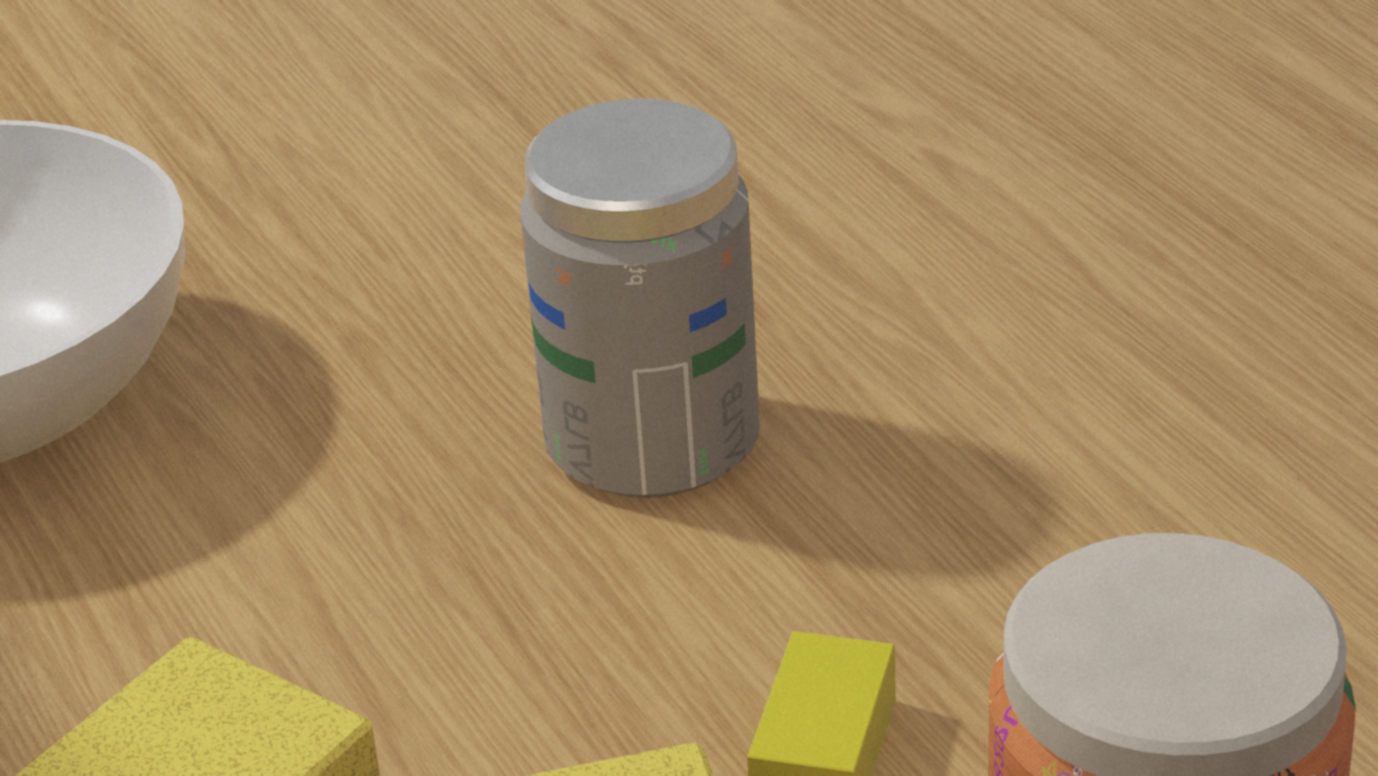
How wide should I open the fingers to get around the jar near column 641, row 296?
2.8 inches
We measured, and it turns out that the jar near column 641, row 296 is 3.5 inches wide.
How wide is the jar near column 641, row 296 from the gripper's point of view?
3.5 inches
